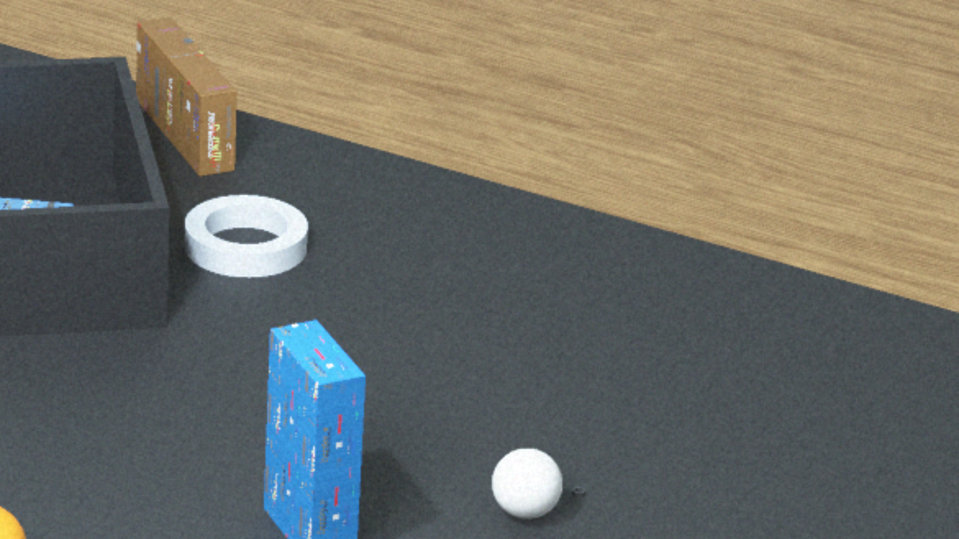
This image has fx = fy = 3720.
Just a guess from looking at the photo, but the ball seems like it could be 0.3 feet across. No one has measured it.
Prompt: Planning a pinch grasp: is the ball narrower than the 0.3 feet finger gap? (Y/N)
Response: Y

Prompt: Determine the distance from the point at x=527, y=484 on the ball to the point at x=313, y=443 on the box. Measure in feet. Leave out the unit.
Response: 0.7

